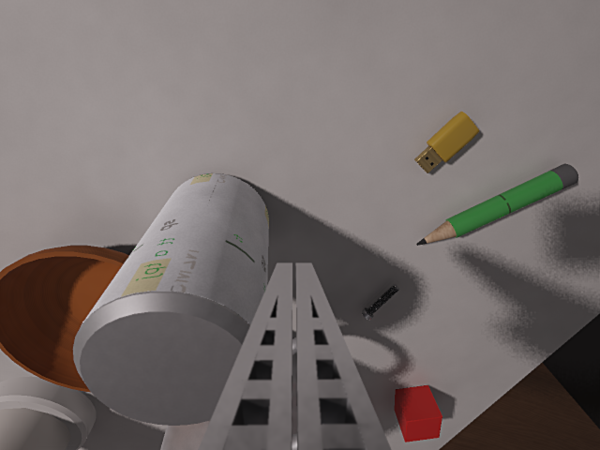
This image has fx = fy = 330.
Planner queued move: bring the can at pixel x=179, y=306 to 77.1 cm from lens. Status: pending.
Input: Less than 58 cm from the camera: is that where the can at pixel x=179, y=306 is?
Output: yes
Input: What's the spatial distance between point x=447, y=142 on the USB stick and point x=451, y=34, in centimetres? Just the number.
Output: 5.8
